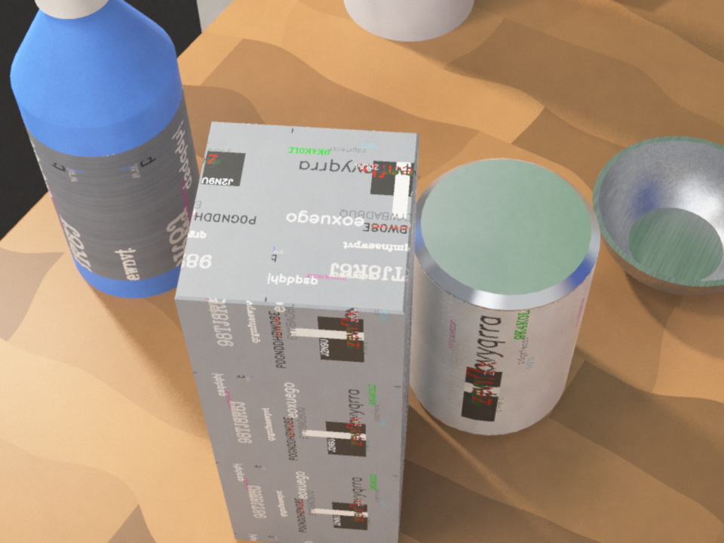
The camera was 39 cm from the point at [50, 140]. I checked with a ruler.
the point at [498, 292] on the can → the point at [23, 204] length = 53 cm.
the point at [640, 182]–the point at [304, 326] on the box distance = 23 cm.
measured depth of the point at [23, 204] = 81 cm.
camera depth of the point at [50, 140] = 39 cm.
